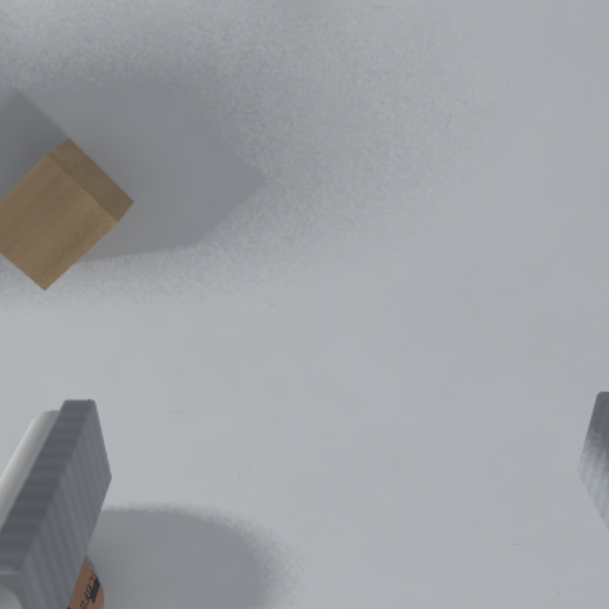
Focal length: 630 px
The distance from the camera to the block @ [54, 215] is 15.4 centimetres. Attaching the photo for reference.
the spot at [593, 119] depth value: 16.2 centimetres
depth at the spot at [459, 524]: 22.7 centimetres
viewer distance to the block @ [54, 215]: 15.4 centimetres
